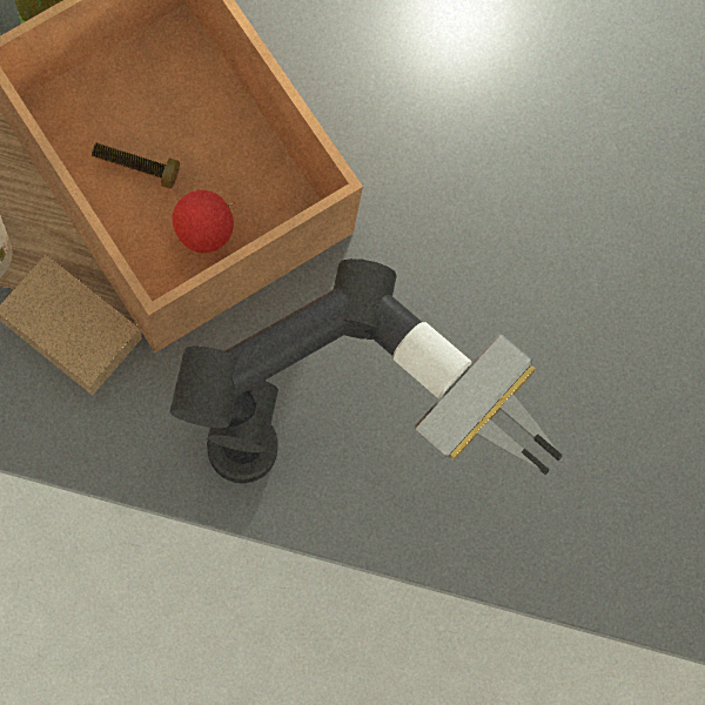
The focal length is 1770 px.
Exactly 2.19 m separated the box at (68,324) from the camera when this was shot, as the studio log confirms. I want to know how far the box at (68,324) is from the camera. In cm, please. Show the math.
Distance = 219.0 cm (from the question)
There's nothing to calculate: the depth is 219.0 cm.
